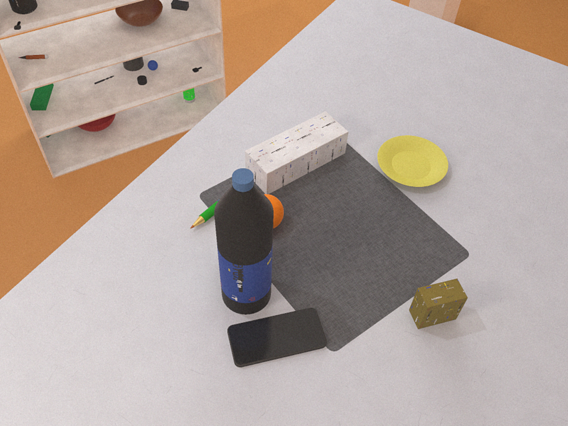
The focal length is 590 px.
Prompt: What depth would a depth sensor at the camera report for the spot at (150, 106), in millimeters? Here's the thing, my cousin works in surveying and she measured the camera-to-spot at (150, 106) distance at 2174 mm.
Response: The answer is 2174 mm.

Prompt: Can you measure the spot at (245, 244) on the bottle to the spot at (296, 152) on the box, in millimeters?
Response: Straight line: 324 mm.

